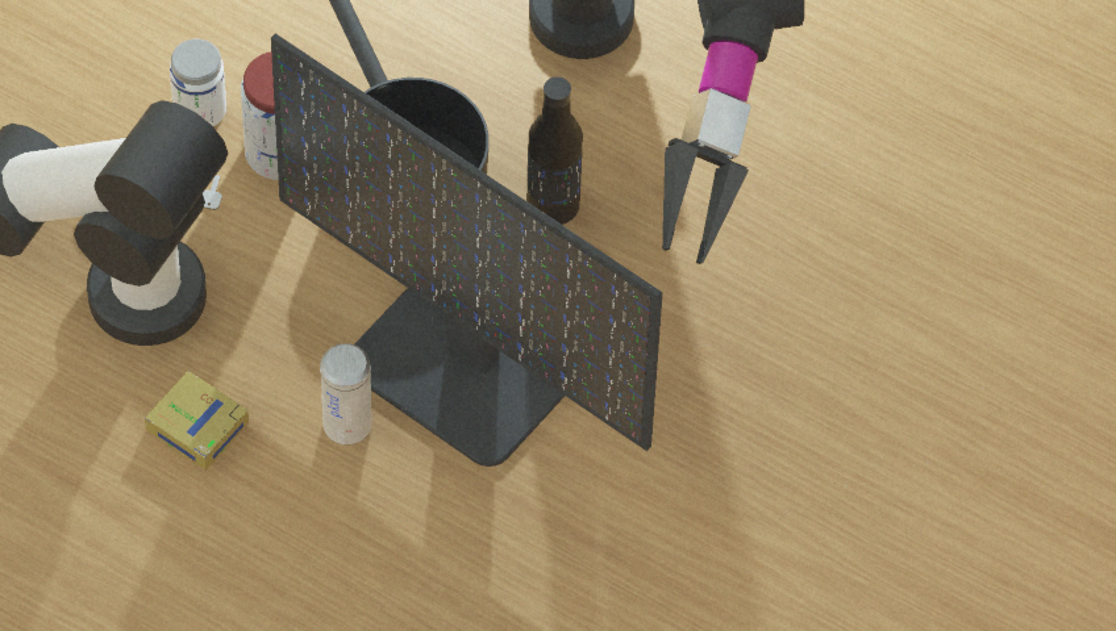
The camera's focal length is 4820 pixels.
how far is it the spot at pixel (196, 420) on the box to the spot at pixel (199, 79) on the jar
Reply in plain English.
Straight-line distance, the spot at pixel (196, 420) on the box to the spot at pixel (199, 79) on the jar: 0.4 m.
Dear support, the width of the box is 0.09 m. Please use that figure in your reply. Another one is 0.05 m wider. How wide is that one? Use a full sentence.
That comes to 0.14 m.
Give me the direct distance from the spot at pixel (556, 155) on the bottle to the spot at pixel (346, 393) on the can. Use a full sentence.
The segment joining the spot at pixel (556, 155) on the bottle and the spot at pixel (346, 393) on the can has a length of 0.37 m.
